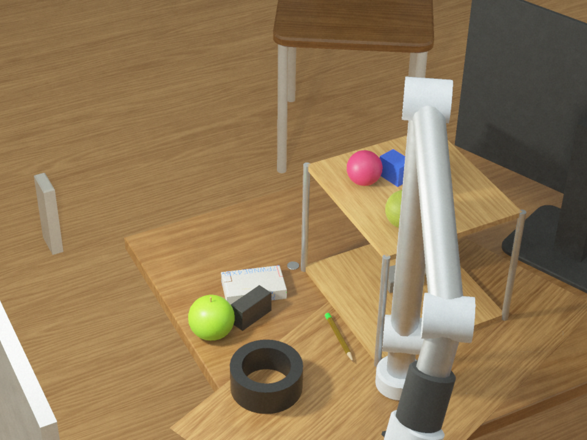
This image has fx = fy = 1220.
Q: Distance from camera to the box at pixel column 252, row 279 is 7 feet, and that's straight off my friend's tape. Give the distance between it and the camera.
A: 7 feet.
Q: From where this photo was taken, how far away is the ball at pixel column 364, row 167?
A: 6 feet.
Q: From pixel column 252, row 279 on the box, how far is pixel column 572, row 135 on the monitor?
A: 2 feet.
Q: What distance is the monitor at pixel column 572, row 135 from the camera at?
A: 7 feet.
